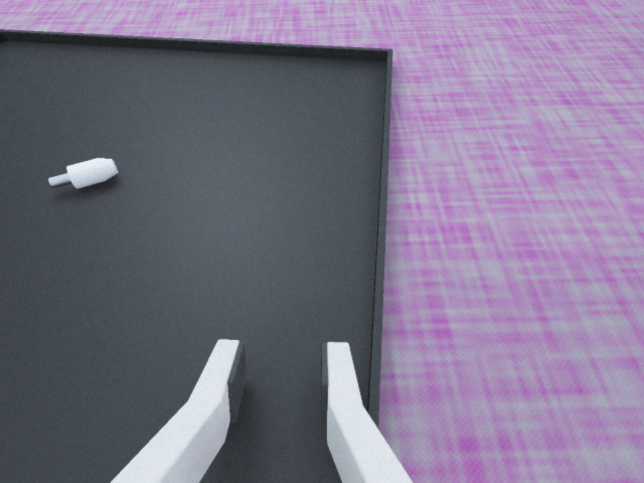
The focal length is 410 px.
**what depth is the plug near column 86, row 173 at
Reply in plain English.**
About 0.202 m from the camera.

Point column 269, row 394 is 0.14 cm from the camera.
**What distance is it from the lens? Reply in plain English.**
About 0.145 m, going by the photo. Is 0.14 cm a typo?

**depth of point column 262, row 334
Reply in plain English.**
Around 0.159 m.

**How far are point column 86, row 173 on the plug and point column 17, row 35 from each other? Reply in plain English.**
~0.194 m

